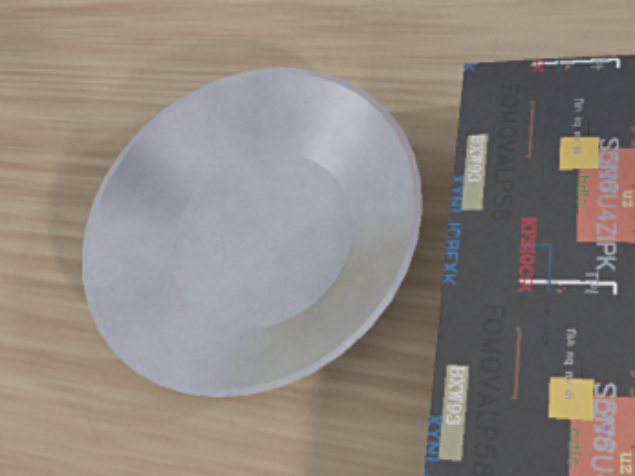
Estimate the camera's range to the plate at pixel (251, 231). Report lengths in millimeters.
Somewhere near 326 millimetres.
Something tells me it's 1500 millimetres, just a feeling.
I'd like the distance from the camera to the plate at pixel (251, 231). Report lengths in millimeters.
The camera is 326 millimetres from the plate at pixel (251, 231).
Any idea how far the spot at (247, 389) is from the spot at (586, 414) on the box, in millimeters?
roughly 125 millimetres
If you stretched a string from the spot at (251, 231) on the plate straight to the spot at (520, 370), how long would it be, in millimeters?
Close to 141 millimetres.
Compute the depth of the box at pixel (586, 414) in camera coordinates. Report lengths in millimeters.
Its depth is about 224 millimetres.
